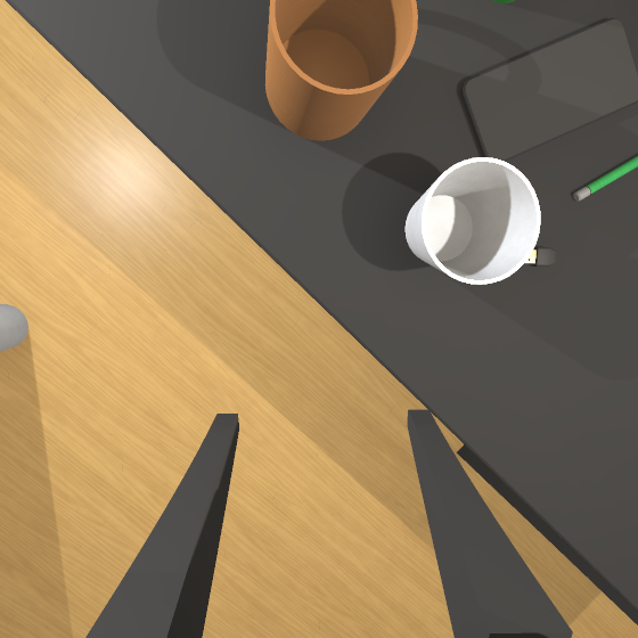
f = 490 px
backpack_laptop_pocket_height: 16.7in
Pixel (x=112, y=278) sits 39.7in from the camera.
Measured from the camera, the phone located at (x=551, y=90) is 16.2in away.
